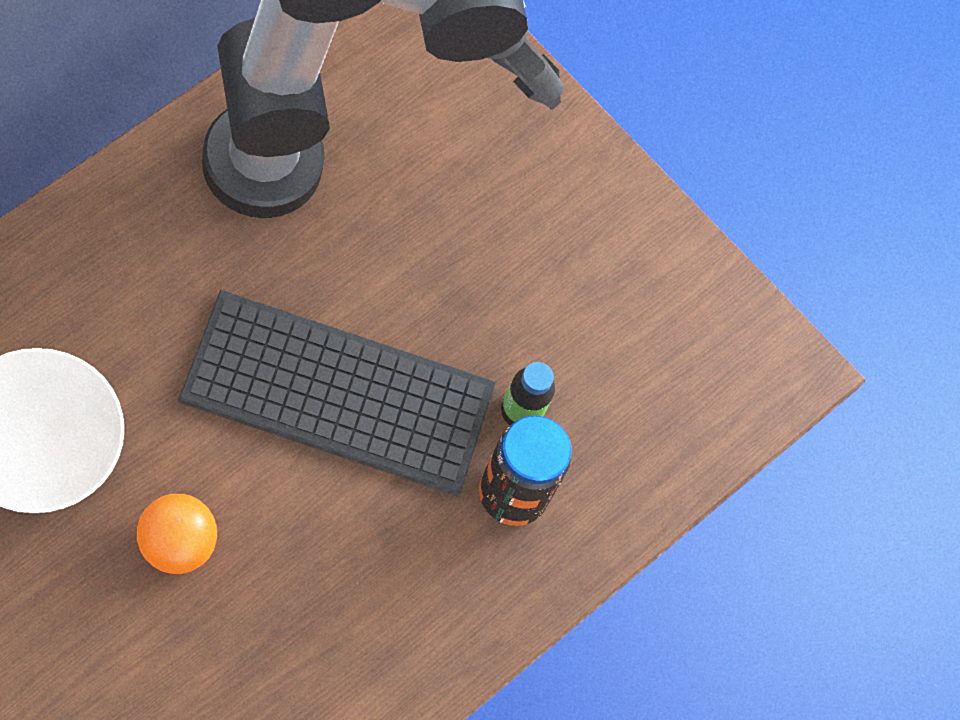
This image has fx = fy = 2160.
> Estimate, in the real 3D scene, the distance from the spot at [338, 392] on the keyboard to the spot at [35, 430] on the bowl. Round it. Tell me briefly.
Estimated: 1 foot.
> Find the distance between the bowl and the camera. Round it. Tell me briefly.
That's 7 feet.
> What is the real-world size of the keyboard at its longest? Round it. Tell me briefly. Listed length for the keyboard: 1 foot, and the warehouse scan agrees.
1 foot end to end.
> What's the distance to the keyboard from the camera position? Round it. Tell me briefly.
7 feet.
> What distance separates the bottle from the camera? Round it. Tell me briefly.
7 feet.
